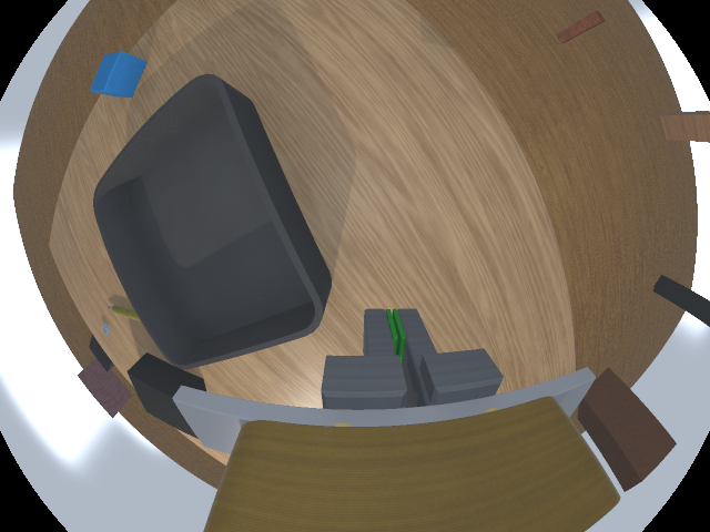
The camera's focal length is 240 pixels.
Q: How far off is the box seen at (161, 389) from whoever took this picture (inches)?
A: 7.4
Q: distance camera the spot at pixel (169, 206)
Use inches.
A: 6.6
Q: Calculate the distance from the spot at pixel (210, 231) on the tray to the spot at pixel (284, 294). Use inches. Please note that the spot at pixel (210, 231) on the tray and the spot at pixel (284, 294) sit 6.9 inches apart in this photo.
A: 6.9
